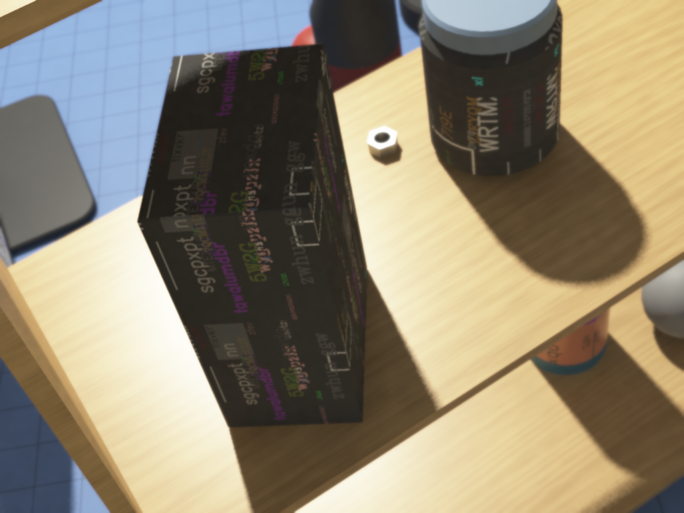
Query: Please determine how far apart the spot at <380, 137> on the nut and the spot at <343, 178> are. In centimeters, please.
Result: Roughly 14.2 centimetres.
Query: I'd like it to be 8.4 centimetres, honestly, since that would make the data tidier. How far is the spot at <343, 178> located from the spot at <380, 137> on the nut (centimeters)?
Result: Roughly 14.2 centimetres.
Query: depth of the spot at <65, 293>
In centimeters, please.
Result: Roughly 58.1 centimetres.
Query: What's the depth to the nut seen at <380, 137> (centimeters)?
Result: Roughly 61.9 centimetres.
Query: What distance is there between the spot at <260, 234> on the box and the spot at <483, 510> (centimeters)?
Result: Roughly 45 centimetres.
